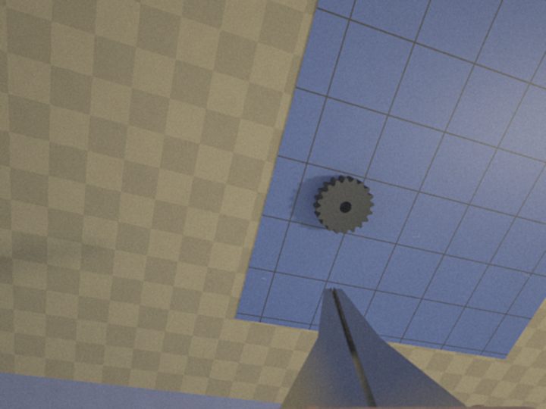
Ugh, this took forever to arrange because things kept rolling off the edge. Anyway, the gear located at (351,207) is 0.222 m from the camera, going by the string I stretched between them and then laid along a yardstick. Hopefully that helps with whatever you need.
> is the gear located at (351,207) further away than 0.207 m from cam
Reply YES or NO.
YES.
